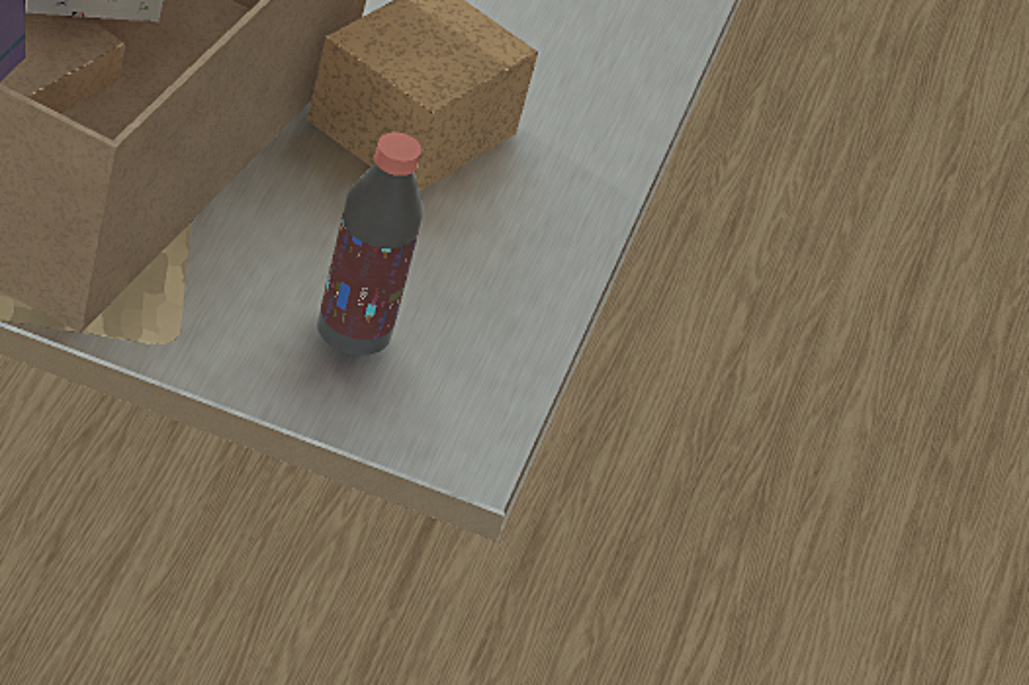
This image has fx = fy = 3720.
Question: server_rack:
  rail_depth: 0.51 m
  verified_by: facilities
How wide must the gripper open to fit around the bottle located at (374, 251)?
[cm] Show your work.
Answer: Distance: about 255.9 cm
Endpoints: (339, 234), (411, 252)
Span in the image = sqrt((411 - 339)^2 + (252 - 234)^2) = 74 px
Real span = distance * span in the image / focal length = 255.9 * 74 / 3720 = 5.1 cm
